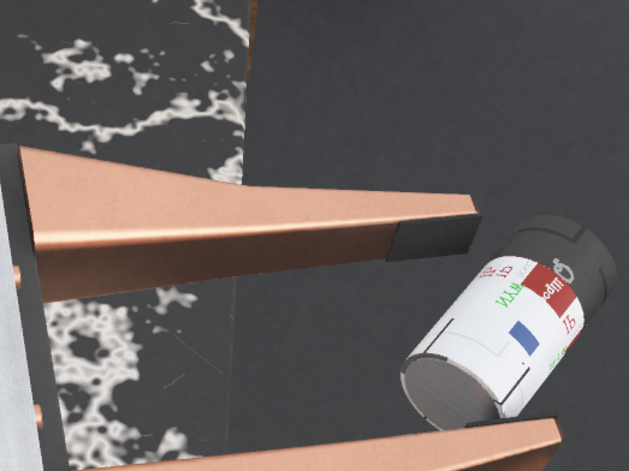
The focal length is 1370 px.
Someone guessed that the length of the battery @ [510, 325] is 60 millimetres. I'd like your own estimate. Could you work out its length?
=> Approx. 56 millimetres.
